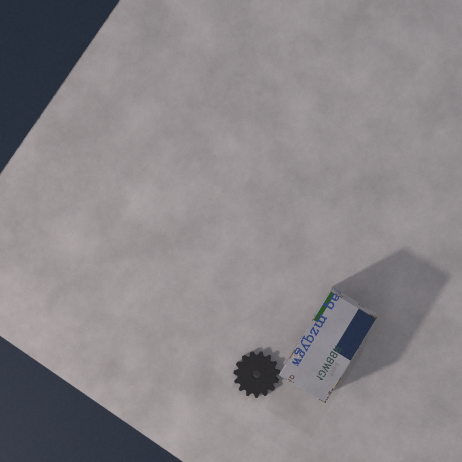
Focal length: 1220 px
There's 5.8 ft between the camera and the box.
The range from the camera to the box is 5.8 ft.
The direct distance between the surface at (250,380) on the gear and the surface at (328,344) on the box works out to 0.5 ft.
